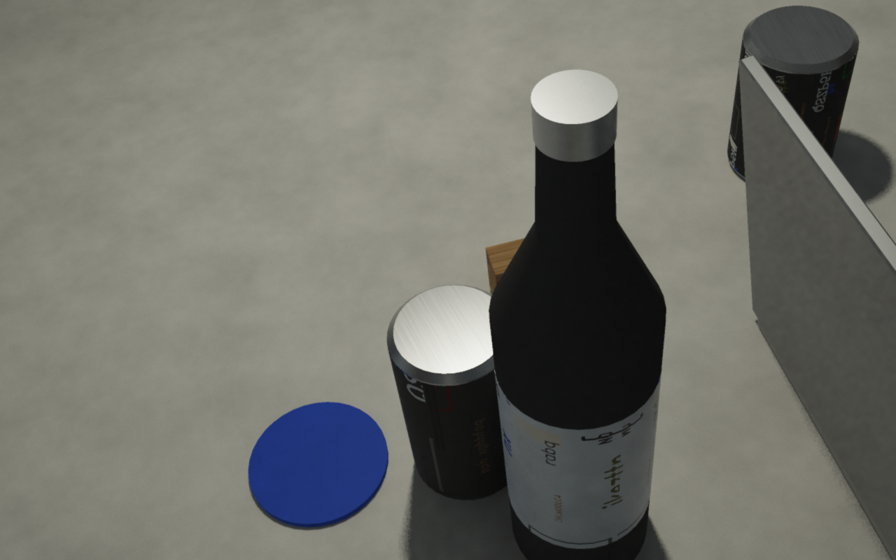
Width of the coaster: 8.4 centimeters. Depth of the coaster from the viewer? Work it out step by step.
Real span = 8.4 cm (from the question)
Edge pixels: (252, 490), (384, 438)
Apparent span = √((384 - 252)² + (490 - 438)²) = 142 px
Focal length ≈ 1020 px
Depth = focal length · real span / apparent span = 1020 · 8.4 / 142 = 60.3 cm
